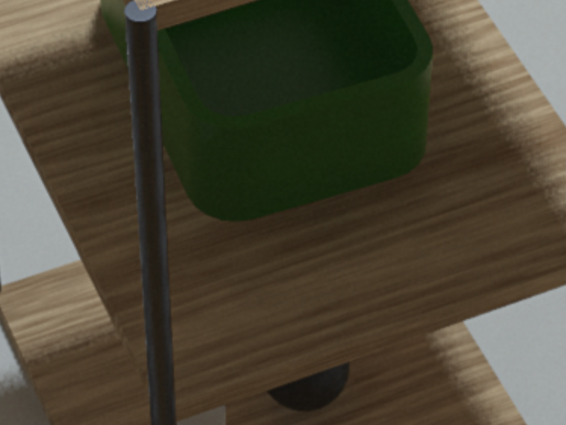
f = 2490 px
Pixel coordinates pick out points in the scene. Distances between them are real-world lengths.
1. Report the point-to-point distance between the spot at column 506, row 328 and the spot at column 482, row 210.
about 0.287 m
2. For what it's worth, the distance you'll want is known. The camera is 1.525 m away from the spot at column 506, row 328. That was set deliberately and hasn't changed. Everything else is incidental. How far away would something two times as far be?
3.05 m
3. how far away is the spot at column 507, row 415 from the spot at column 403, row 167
about 0.279 m
